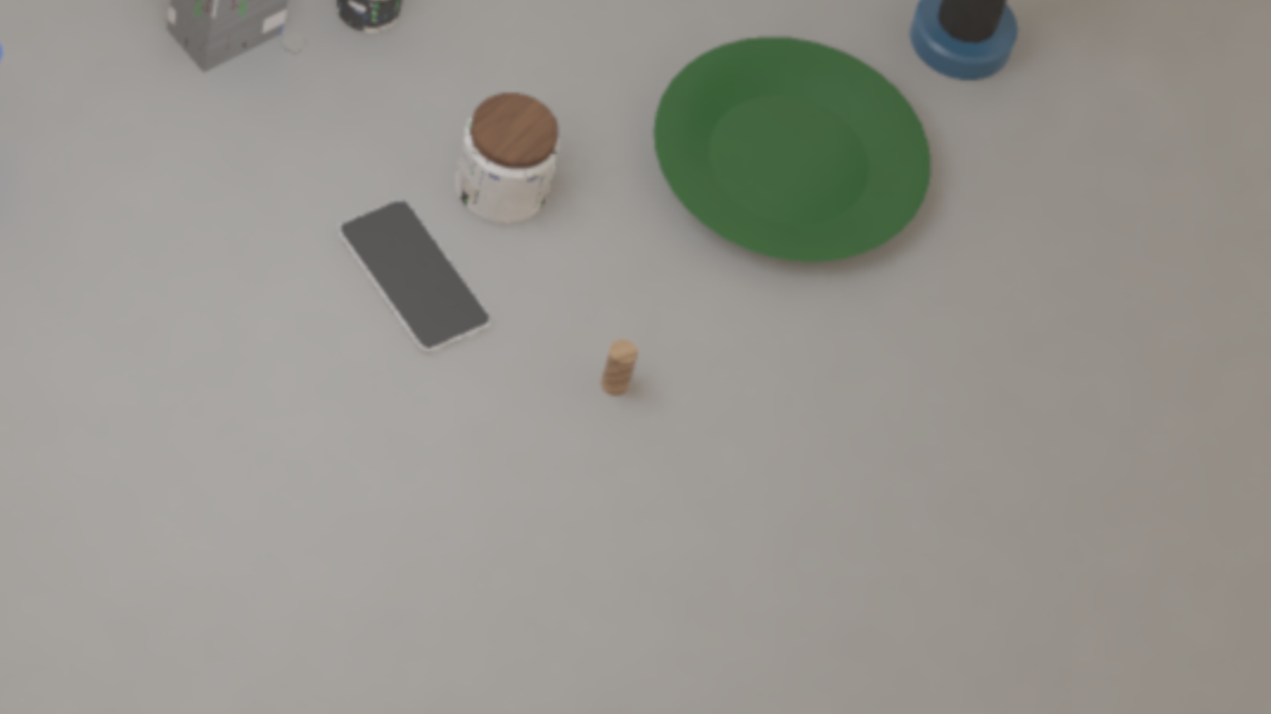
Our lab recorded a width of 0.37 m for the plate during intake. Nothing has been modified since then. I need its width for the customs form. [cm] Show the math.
Physical size = 37.0 cm (as stated)
No estimate is needed, so the answer is 37.0 cm.
